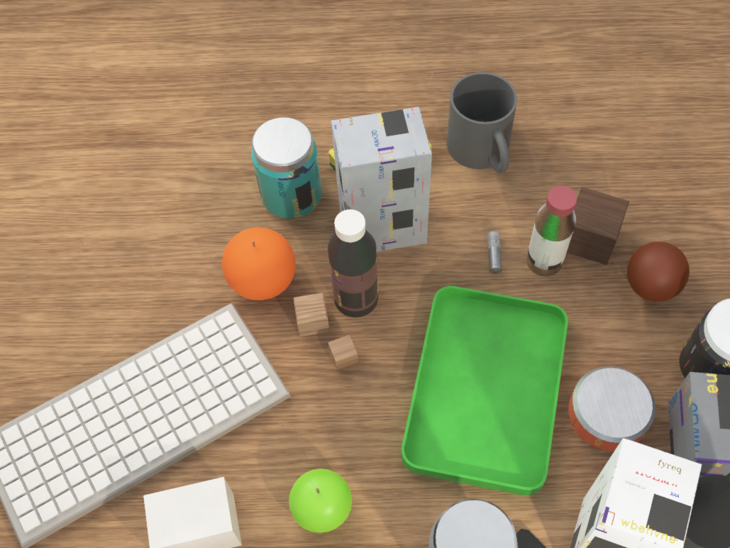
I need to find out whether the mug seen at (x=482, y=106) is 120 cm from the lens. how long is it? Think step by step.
Distance from the camera ~ 108.6 cm
Edges: (474, 168), (487, 72)
Size in the image = sqrt((487 - 474)**2 + (168 - 72)**2) = 97 px
Focal length ~ 900 px
Actual size = distance from the camera * size in the image / focal length = 108.6 * 97 / 900 = 11.7 cm
